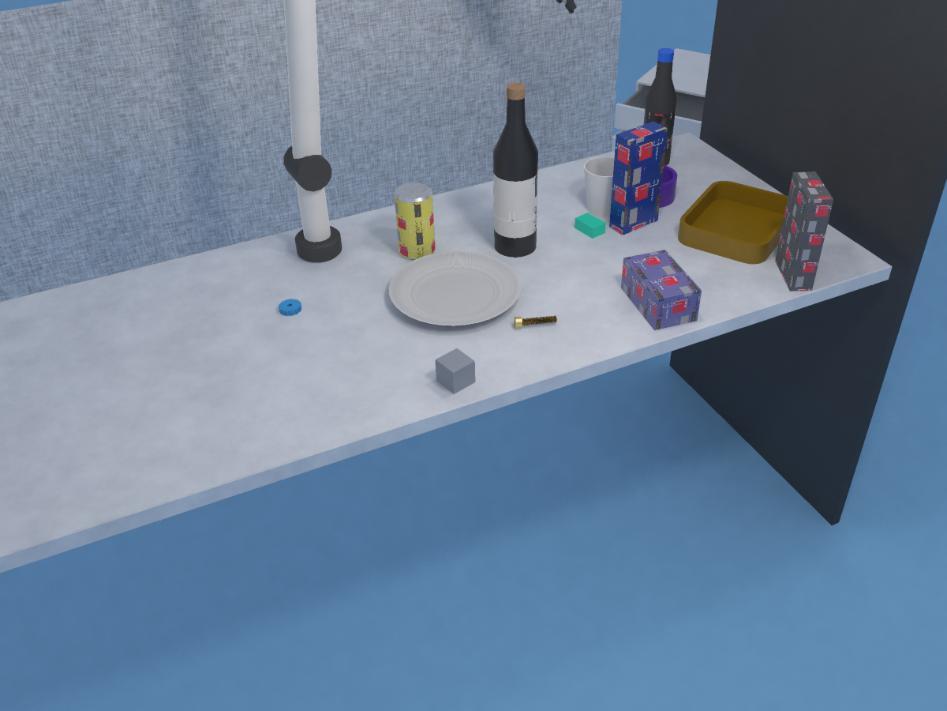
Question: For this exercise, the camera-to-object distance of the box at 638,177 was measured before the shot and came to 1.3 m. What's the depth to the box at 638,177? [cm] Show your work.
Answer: Depth = 130.0 cm (your figure)
There's nothing to calculate: the depth is 130.0 cm.
